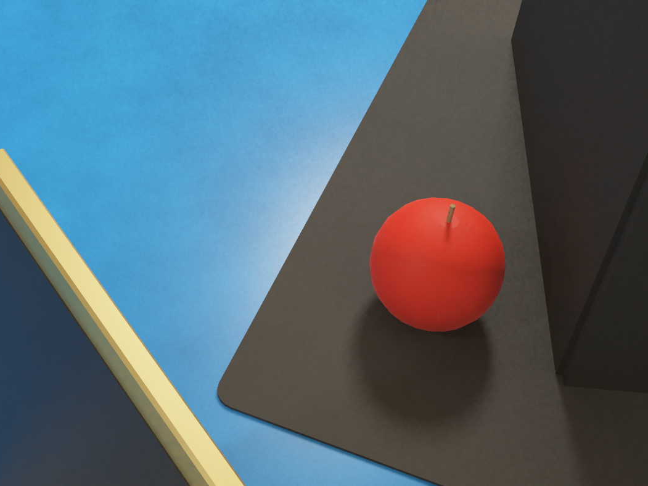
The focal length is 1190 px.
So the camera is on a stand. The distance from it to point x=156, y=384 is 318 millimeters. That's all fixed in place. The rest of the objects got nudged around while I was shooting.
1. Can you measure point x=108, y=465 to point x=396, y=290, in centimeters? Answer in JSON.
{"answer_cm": 26.7}
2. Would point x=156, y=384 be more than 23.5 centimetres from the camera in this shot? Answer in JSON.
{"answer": true}
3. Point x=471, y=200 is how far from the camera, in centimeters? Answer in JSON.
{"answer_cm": 70}
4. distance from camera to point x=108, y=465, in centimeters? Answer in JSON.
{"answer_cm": 34.9}
